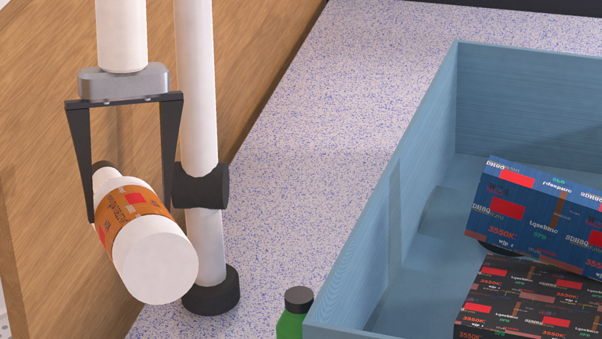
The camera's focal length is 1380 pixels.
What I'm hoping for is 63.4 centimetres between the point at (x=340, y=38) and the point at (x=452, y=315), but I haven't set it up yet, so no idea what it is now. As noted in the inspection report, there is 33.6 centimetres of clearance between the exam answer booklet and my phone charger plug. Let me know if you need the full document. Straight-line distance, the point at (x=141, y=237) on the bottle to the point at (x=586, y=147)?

88.1 centimetres

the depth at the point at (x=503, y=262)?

154.4 centimetres

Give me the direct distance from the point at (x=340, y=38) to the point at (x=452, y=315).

70.4 centimetres

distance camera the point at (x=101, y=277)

150.7 centimetres

